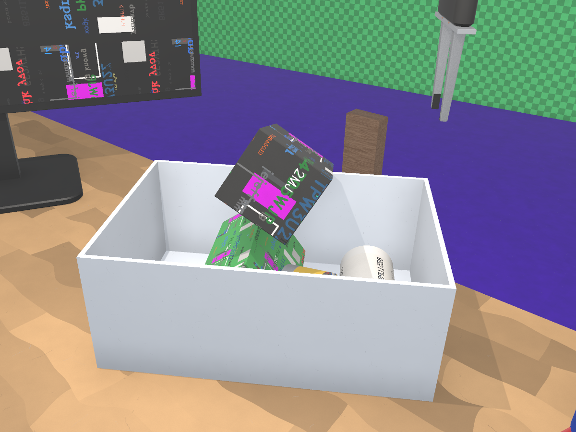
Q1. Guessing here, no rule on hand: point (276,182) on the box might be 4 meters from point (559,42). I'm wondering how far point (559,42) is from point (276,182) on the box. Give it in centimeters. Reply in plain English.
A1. As the crow flies, point (276,182) on the box to point (559,42) is 348.9 cm.

